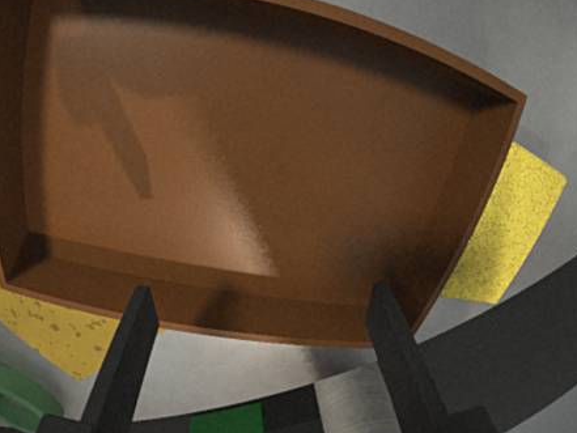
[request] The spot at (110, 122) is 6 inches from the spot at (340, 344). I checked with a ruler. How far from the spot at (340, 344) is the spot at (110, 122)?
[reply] 6 inches
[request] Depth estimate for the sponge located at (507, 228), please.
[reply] 6.2 inches
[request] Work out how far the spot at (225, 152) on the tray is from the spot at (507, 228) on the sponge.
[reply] 5.9 inches
